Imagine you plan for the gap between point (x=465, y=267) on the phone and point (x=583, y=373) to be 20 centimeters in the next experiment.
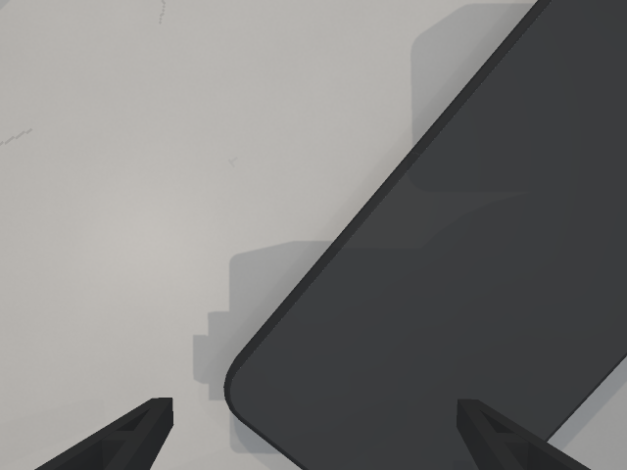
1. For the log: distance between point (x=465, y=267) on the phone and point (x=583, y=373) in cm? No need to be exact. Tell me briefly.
They're about 4 centimeters apart.
